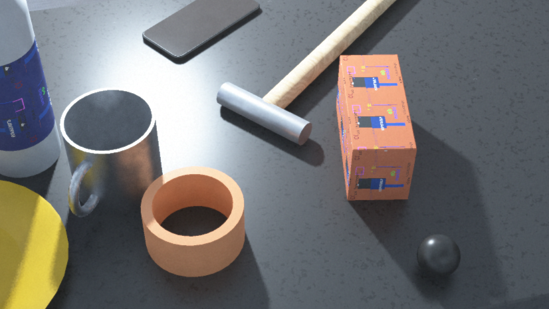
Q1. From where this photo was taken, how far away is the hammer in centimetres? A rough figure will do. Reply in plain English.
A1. About 97 cm from the camera.

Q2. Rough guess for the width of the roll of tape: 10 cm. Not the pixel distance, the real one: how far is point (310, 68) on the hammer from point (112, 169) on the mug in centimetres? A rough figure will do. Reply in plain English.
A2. It comes to 28 cm.

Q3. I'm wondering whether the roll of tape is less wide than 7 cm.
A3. nope

